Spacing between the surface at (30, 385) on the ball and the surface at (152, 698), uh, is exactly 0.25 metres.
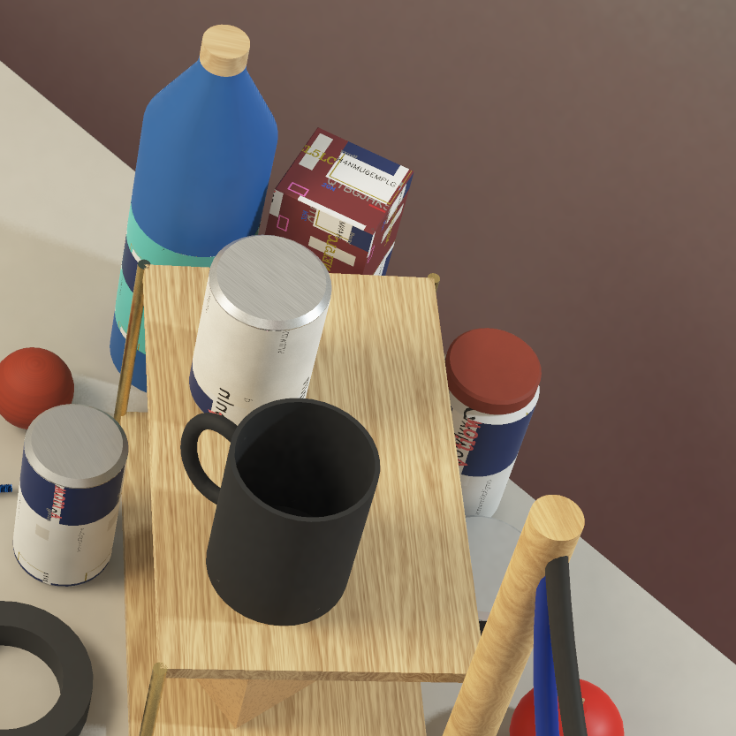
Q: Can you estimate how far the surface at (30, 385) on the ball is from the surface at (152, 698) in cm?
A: 25 cm, as you mentioned.
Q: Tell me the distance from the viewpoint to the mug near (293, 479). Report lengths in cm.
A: The camera is 119 cm from the mug near (293, 479).
